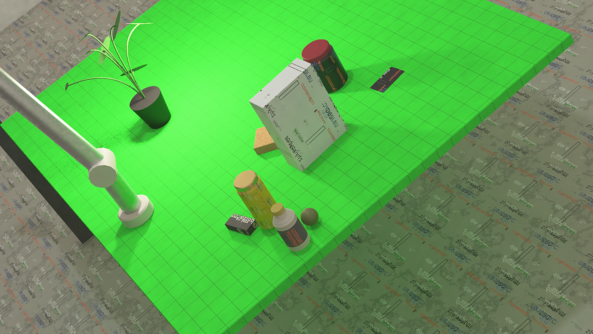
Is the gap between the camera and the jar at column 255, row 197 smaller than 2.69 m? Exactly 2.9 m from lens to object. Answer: nope
